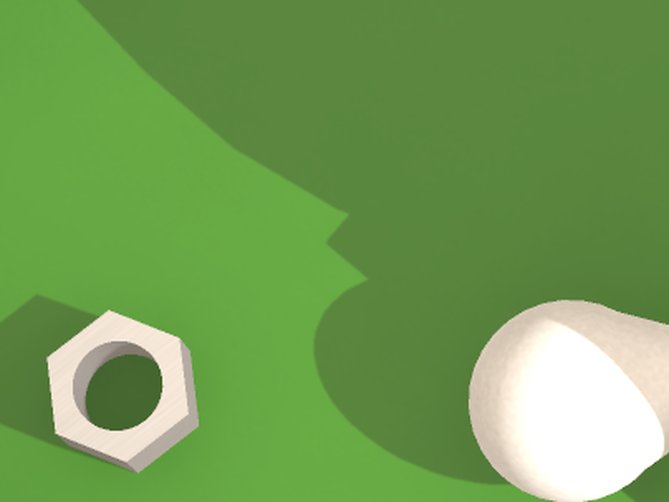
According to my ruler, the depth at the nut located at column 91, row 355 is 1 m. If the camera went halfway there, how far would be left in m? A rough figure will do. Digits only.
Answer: 0.5
